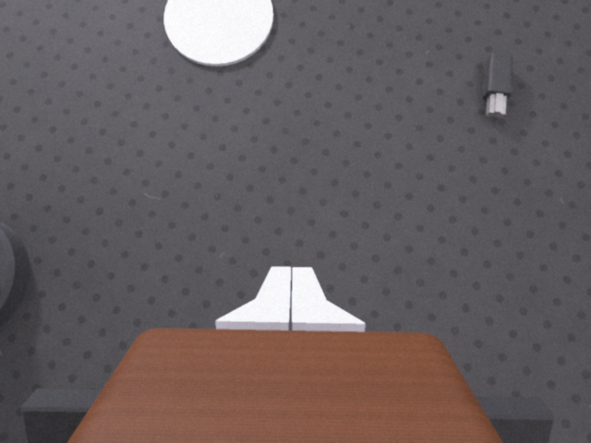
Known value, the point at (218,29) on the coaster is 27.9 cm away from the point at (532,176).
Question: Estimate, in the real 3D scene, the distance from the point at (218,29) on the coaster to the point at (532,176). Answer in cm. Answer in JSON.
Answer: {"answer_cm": 27.9}

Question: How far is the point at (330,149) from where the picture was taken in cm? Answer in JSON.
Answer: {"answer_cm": 35.2}

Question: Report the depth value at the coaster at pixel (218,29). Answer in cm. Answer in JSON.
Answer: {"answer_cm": 37.4}

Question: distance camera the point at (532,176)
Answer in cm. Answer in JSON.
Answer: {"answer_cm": 34.4}

